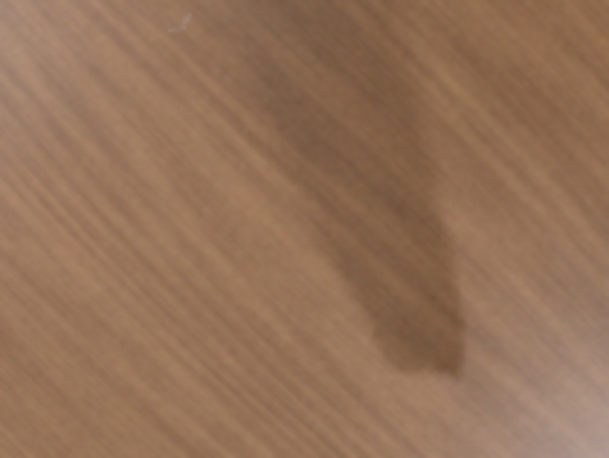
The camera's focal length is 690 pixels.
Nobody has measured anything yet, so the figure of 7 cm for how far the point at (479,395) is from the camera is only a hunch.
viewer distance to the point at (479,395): 9 cm.
